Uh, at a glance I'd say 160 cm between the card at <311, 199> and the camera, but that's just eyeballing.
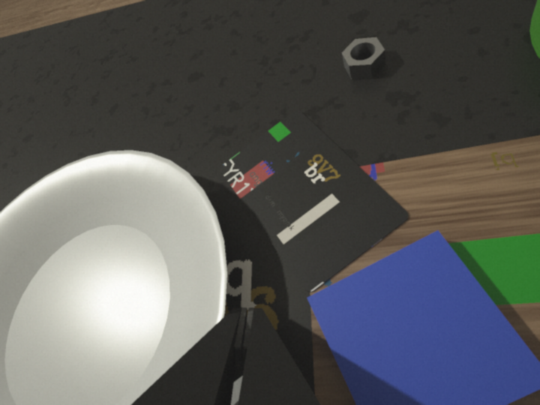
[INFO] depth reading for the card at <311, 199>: 17 cm
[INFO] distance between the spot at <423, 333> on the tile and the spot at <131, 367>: 12 cm
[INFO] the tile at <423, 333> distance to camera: 12 cm
